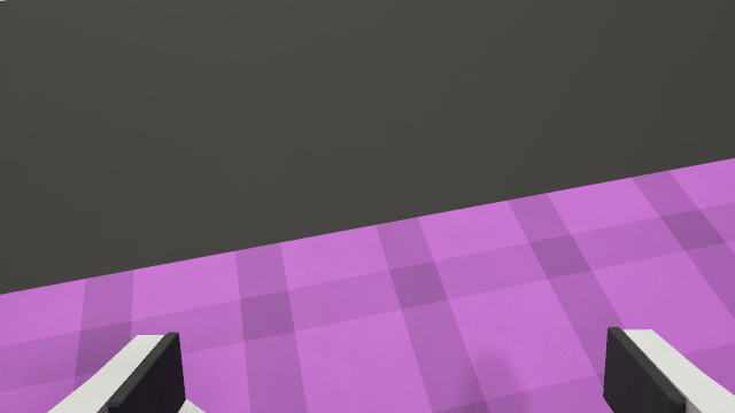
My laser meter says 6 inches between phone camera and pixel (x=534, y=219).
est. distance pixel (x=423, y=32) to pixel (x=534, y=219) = 4 inches
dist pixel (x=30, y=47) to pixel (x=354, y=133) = 5 inches
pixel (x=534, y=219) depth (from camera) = 6 inches
